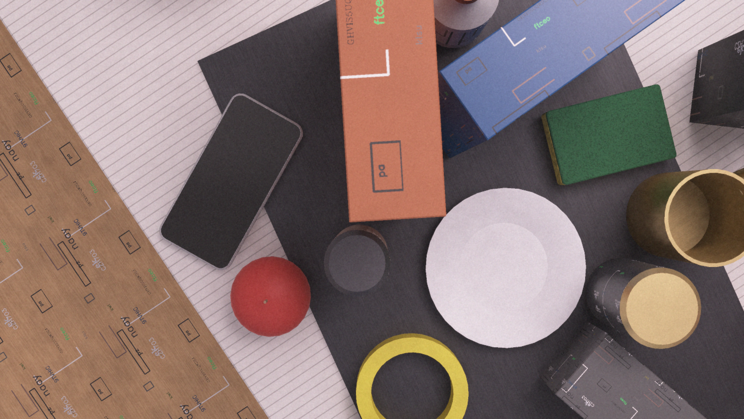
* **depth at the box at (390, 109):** 49.8 cm
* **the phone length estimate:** 15.6 cm
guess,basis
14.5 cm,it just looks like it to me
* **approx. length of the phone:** 15.6 cm
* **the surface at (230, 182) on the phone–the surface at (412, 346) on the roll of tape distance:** 22.7 cm
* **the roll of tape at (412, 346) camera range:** 80.6 cm
